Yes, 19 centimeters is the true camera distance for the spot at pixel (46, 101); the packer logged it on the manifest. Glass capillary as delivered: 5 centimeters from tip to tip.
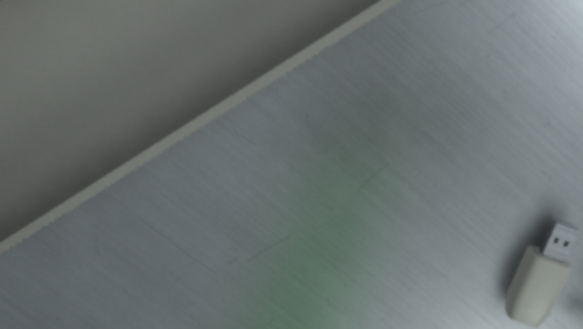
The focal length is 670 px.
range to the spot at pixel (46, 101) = 19 centimeters.
